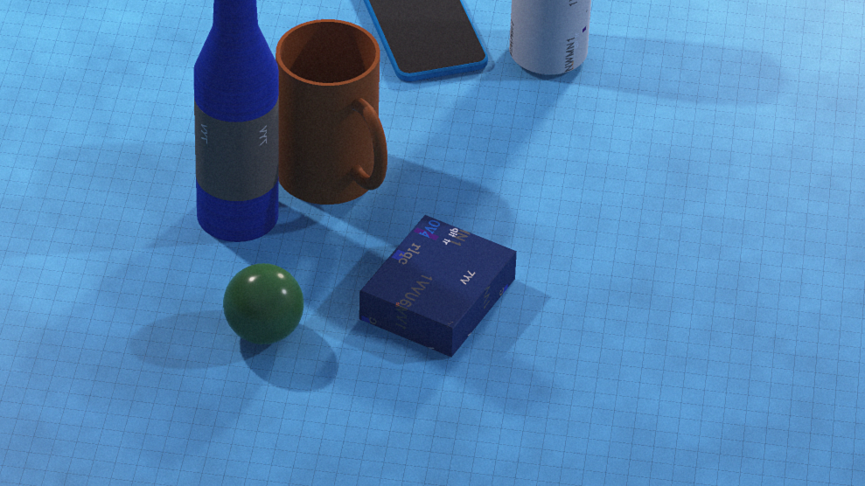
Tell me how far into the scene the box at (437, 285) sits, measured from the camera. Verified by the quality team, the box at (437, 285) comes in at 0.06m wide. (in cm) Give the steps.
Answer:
True size ~ 6.0 cm (from the question)
Edges: (384, 262), (491, 307)
Size in the image = sqrt((491 - 384)**2 + (307 - 262)**2) = 116 px
Focal length ~ 3630 px
Depth = focal length * true size / size in the image = 3630 * 6.0 / 116 = 187.8 cm
